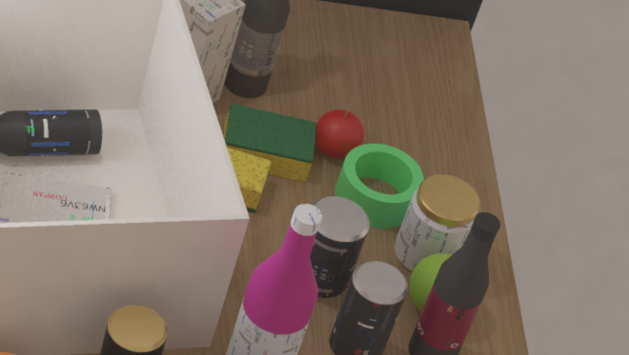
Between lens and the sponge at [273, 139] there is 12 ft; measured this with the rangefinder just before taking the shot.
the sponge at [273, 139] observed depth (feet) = 12
